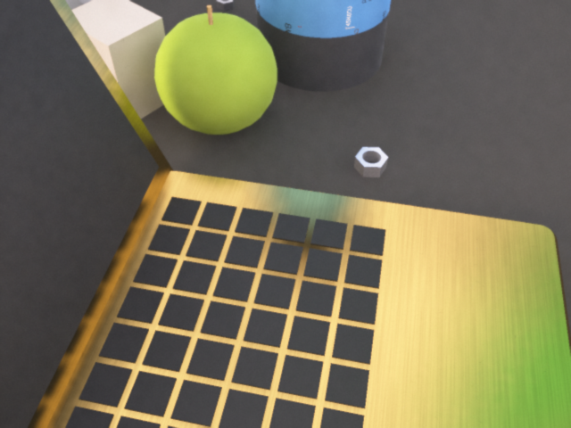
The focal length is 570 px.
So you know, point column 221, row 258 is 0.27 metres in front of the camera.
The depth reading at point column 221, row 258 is 0.27 metres.
